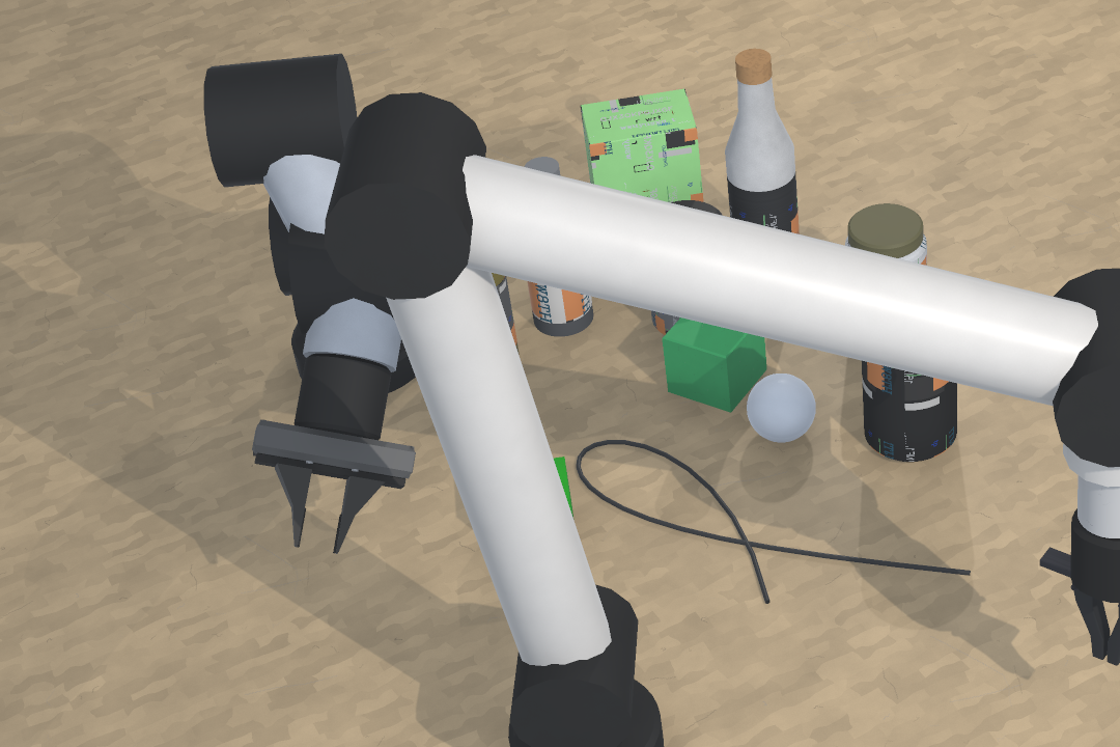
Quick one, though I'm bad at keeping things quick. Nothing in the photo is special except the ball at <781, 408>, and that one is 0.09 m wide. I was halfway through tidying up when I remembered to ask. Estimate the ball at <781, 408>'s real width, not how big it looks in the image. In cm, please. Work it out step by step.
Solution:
Actual size = 9.0 cm (given)
So the width is 9.0 cm.
